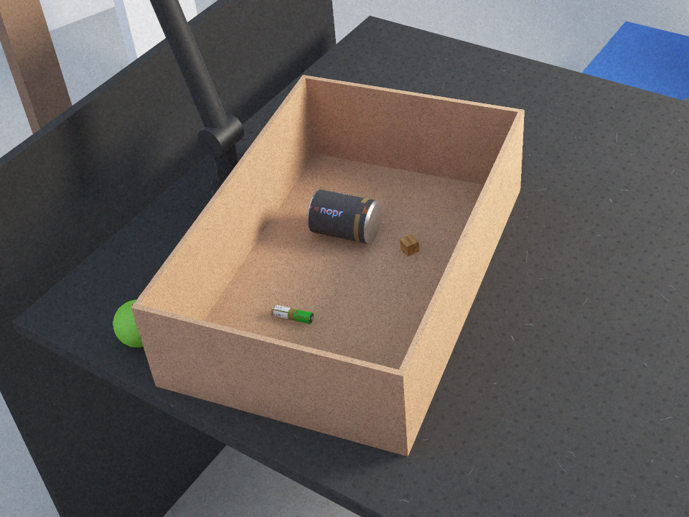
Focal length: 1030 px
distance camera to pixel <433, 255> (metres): 1.7
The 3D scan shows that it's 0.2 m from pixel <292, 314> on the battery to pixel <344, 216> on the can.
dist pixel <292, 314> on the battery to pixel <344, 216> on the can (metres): 0.2
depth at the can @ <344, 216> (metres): 1.72
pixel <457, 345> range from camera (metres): 1.58
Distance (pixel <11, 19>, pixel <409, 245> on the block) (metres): 1.3
